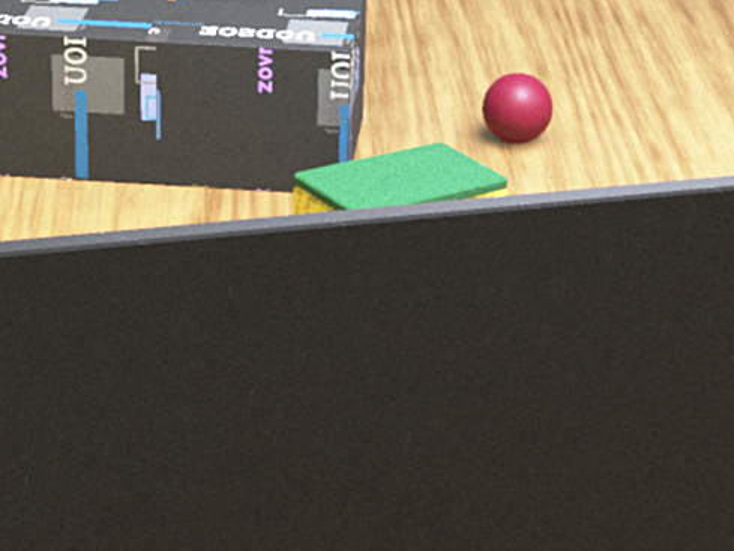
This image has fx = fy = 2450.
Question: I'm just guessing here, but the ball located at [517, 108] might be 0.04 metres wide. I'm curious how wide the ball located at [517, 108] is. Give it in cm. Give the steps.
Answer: Depth ≈ 136.0 cm
Edge pixels: (493, 132), (542, 82)
Size in pixels = √((542 - 493)² + (132 - 82)²) = 70 px
Real size = depth · size in pixels / focal length = 136.0 · 70 / 2450 = 3.9 cm
